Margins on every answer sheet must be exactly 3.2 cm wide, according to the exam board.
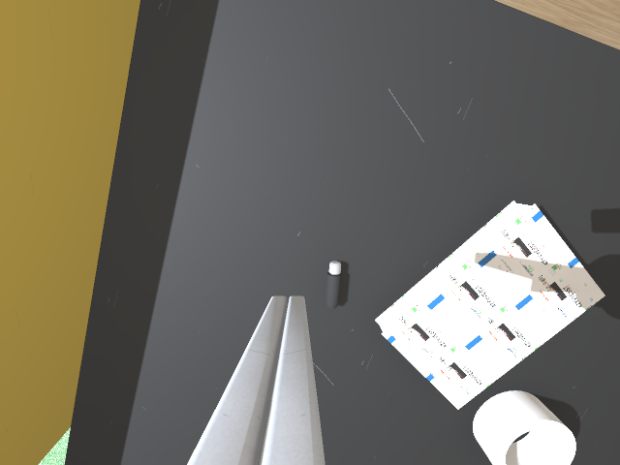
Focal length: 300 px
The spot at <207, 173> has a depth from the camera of 32.7 cm.
